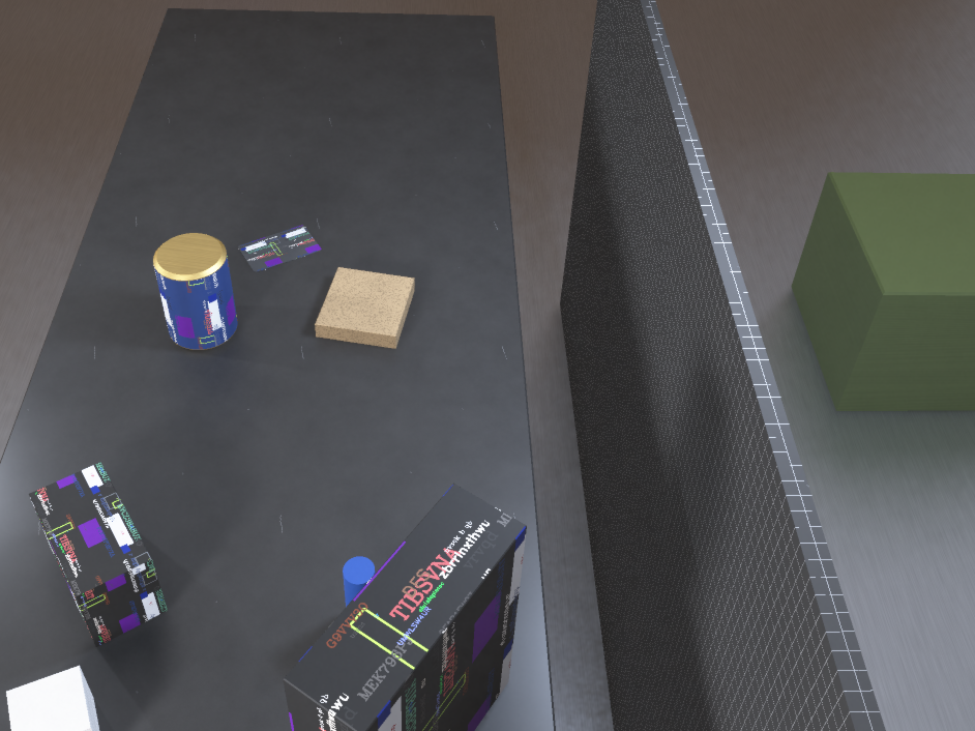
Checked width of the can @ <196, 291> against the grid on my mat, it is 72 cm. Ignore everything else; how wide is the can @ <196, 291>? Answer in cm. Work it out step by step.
72 cm can't be right, so I'll go by the picture.
Depth ≈ 111.4 cm
Edge pixels: (161, 298), (231, 284)
Size in the image = √((231 - 161)² + (298 - 284)²) = 71 px
Focal length ≈ 1070 px
Real size = depth · size in the image / focal length = 111.4 · 71 / 1070 = 7.4 cm
